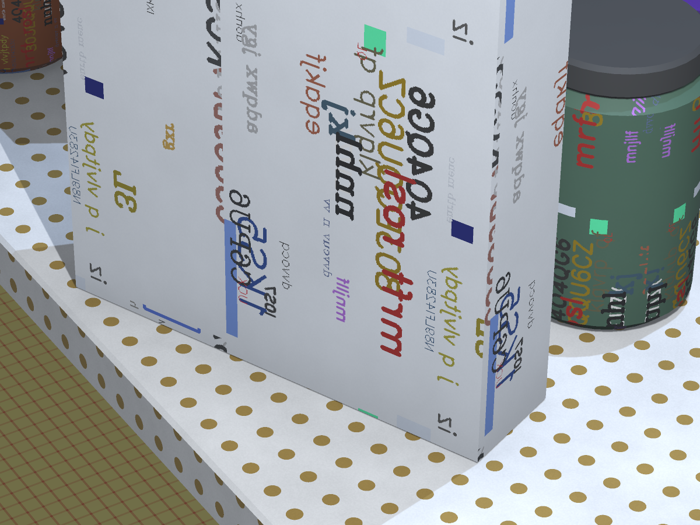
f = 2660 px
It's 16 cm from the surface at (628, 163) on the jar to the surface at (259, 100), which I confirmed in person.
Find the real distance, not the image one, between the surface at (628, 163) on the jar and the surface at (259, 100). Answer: 16 cm
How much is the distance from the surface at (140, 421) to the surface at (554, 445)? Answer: ~17.7 cm
